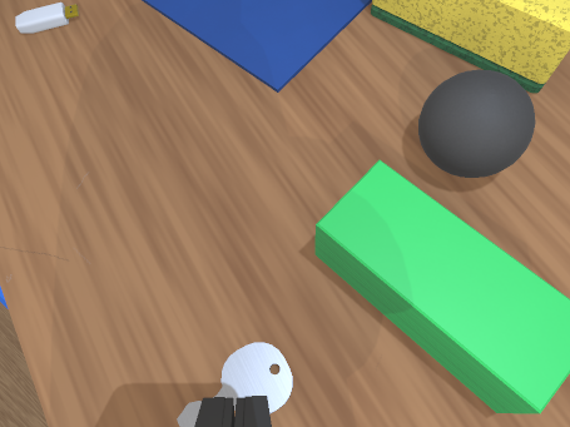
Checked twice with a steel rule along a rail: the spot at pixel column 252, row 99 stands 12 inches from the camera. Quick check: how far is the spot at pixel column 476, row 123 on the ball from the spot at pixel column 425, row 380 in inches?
5 inches.
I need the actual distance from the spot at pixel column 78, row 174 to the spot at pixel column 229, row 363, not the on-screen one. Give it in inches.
6 inches.
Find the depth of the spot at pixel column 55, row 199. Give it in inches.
11.2 inches.
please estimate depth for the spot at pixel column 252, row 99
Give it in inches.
12 inches.
